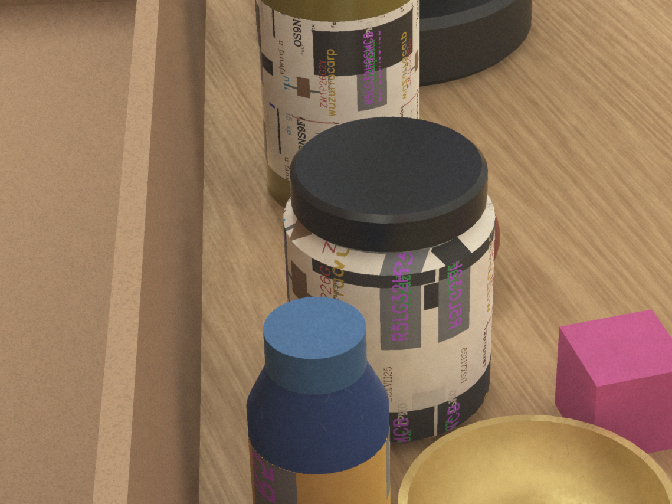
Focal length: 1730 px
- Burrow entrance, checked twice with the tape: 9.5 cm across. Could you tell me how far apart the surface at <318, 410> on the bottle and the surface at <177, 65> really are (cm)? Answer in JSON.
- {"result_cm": 14.8}
